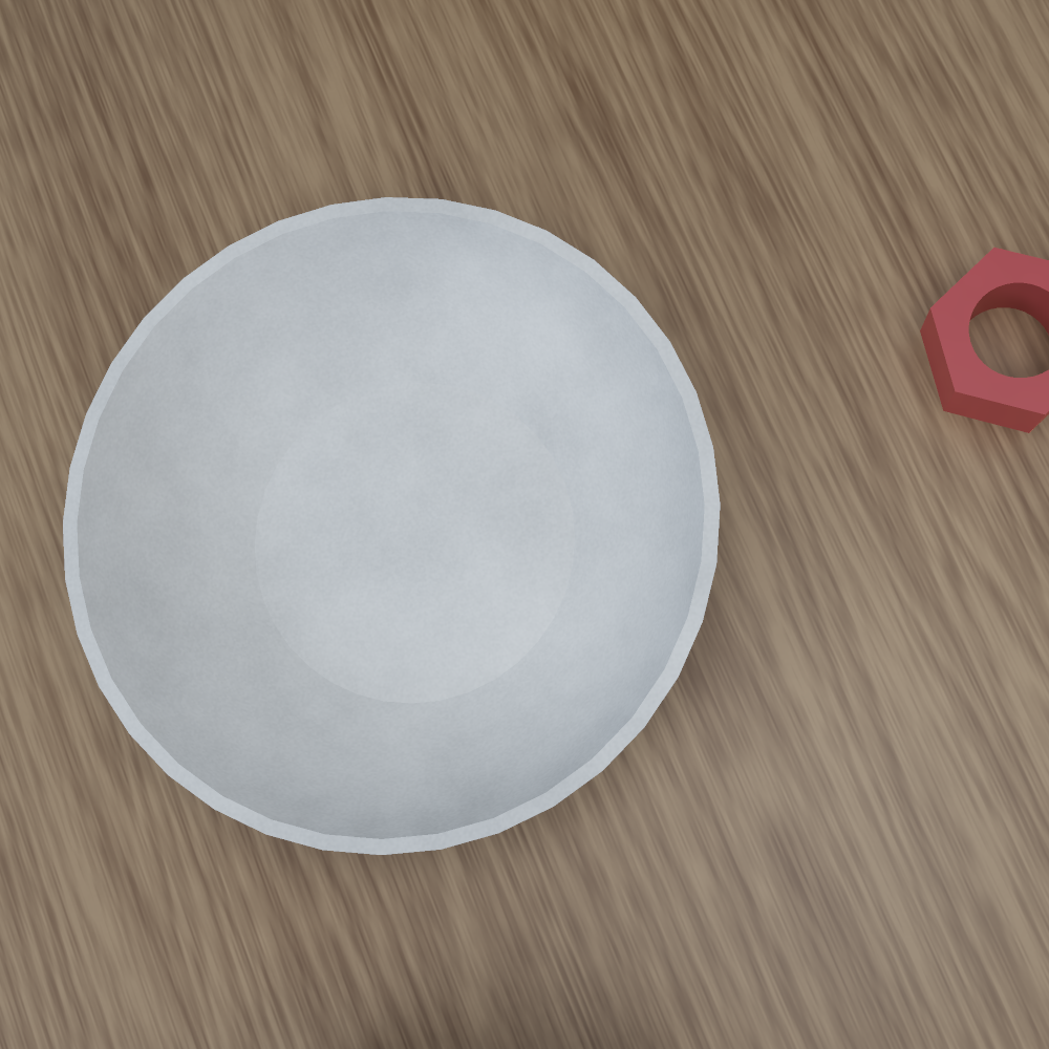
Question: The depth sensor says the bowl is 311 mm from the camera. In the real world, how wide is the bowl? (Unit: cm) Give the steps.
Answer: Depth ≈ 31.1 cm (your figure)
Endpoints: (155, 762), (626, 291)
Apparent size = √((626 − 155)² + (762 − 291)²) = 666 px
Focal length ≈ 1600 px
Physical size = depth × apparent size / focal length = 31.1 × 666 / 1600 = 12.9 cm
